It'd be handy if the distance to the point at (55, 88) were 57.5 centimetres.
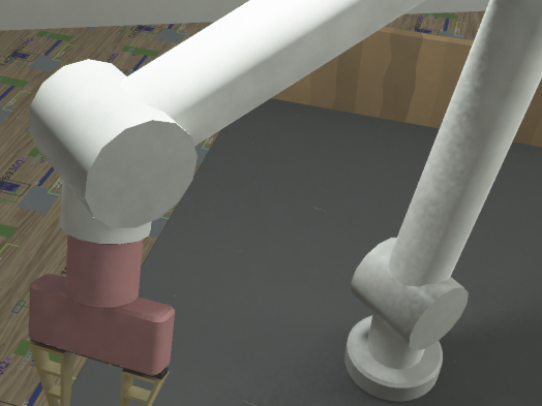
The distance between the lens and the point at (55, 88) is 55.9 centimetres.
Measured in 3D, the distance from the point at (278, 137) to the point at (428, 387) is 58.2 centimetres.
